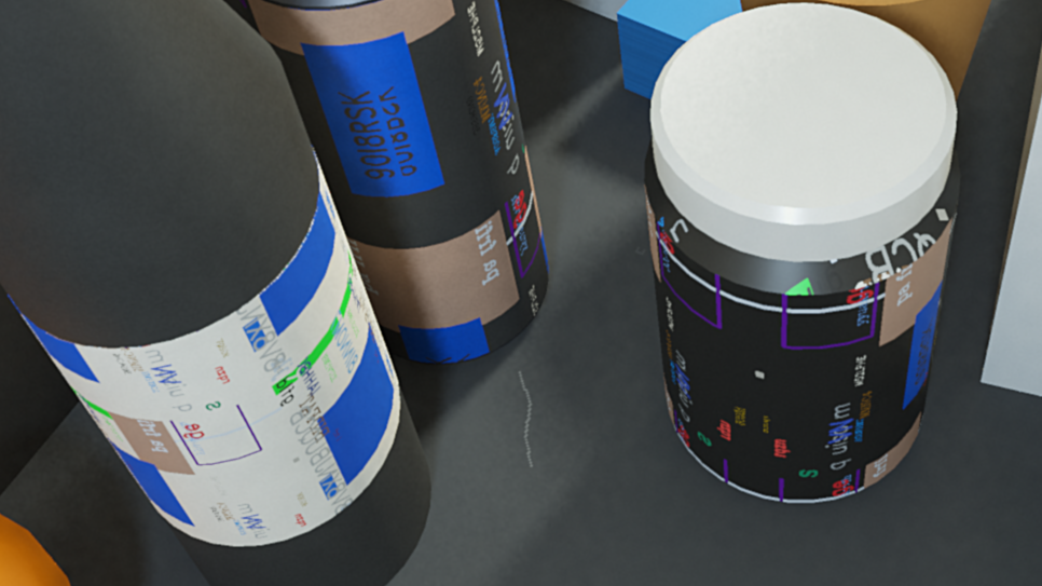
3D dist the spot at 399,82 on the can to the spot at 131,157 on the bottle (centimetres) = 7.9
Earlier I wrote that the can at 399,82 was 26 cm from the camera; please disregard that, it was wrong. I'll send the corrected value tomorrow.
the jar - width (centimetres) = 5.7
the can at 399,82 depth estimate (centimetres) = 28
